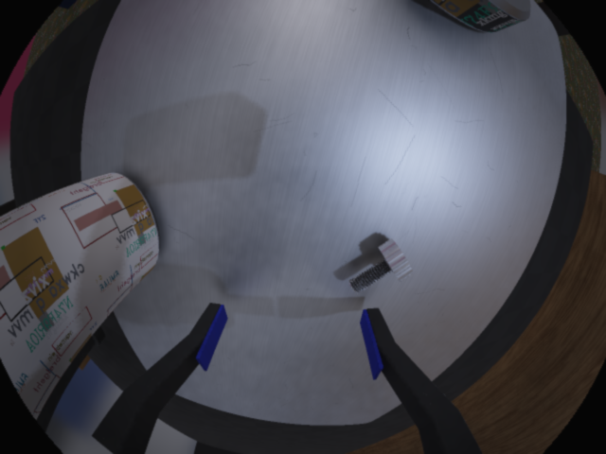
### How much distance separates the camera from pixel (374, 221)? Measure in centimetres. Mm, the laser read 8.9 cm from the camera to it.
8.9 cm

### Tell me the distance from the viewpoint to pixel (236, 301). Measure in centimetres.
10.9 cm

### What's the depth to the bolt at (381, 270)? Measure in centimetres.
8.5 cm

